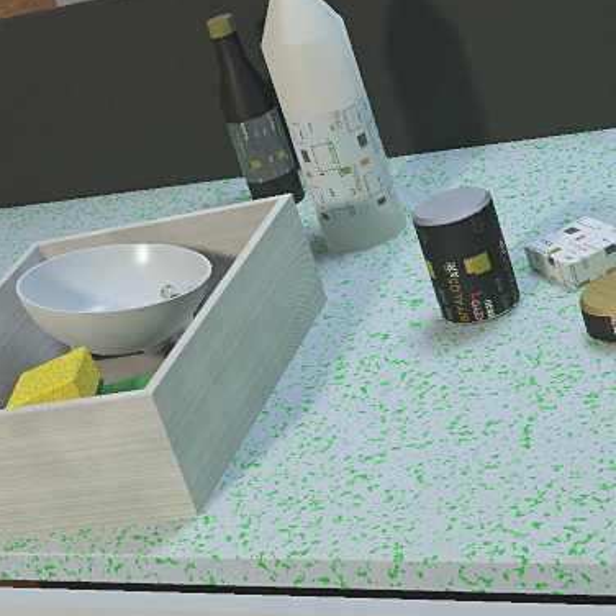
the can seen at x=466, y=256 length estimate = 0.13 m
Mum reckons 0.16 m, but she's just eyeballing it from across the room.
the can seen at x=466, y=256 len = 0.13 m
